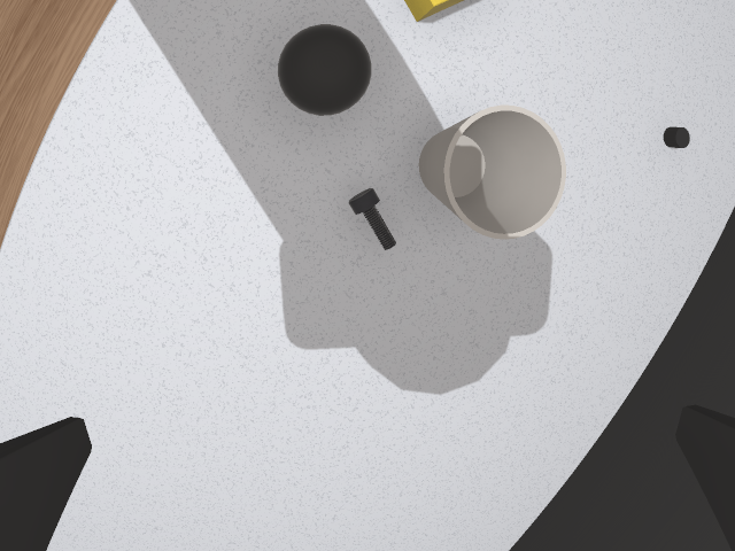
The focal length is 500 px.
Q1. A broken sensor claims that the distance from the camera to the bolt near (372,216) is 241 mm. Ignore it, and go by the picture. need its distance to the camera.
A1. 328 mm

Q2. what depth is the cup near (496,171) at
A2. 326 mm

